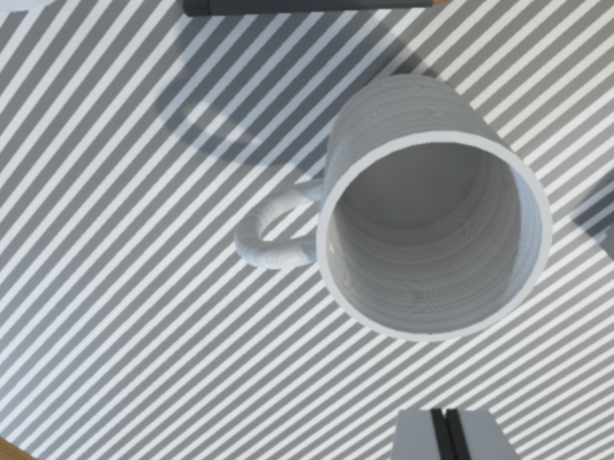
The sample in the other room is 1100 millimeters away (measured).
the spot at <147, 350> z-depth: 315 millimeters
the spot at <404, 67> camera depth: 239 millimeters
